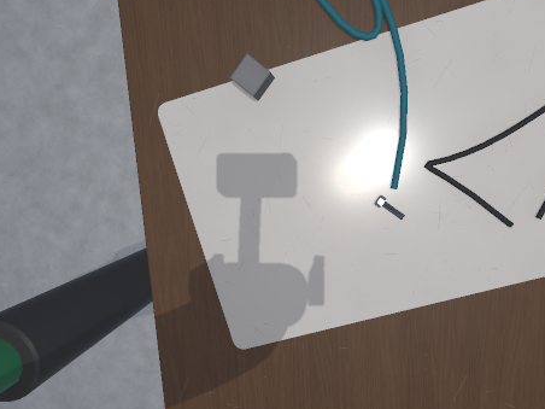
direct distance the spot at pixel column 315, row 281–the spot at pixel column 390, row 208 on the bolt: 0.1 metres.
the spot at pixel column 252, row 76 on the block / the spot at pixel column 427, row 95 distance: 0.153 metres.
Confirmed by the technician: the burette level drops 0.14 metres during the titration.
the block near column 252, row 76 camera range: 0.343 metres.
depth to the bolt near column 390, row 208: 0.352 metres.
